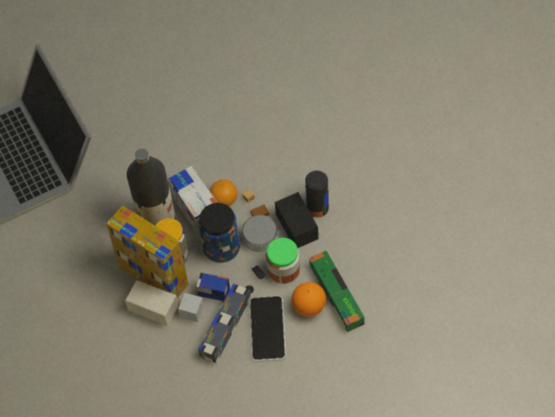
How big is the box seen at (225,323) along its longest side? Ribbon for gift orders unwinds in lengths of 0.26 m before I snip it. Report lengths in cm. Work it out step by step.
Distance from the camera ≈ 330.6 cm
Endpoints: (206, 358), (243, 287)
Apparent size = √((243 - 206)² + (358 - 287)²) = 80 px
Focal length ≈ 1460 px
Physical size = distance from the camera × apparent size / focal length = 330.6 × 80 / 1460 = 18.1 cm
